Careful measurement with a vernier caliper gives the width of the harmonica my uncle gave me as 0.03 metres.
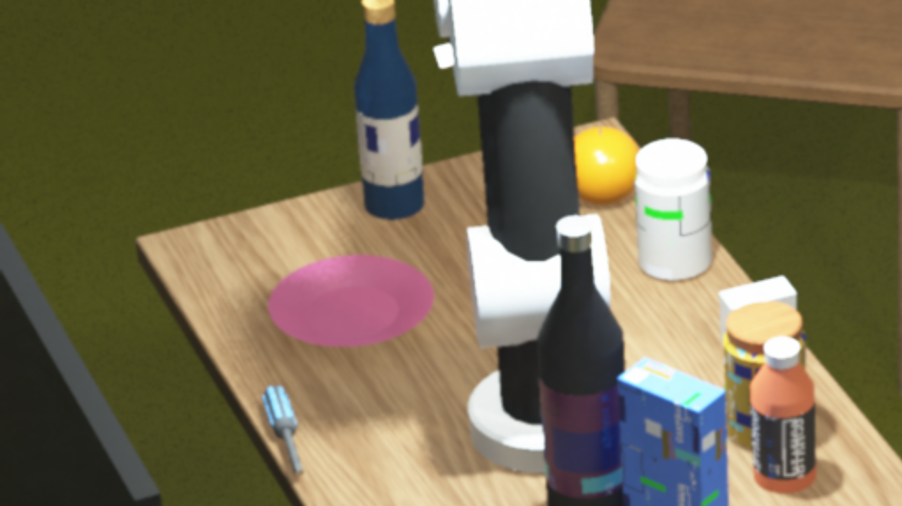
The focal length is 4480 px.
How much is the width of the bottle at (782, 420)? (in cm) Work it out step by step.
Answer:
Depth ≈ 397.0 cm
Edges: (752, 416), (814, 416)
Size in the image = 814 − 752 = 62 px
Real size = depth × size in the image / focal length = 397.0 × 62 / 4480 = 5.5 cm
